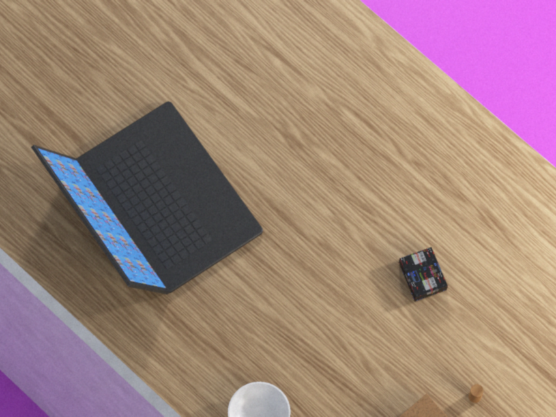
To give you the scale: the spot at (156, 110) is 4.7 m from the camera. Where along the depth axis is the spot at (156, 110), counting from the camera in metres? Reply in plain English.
The range from the camera to the spot at (156, 110) is 4.7 m.

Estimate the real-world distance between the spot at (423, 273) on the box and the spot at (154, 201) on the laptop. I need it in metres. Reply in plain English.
Measured in 3D, the distance from the spot at (423, 273) on the box to the spot at (154, 201) on the laptop is 0.56 m.

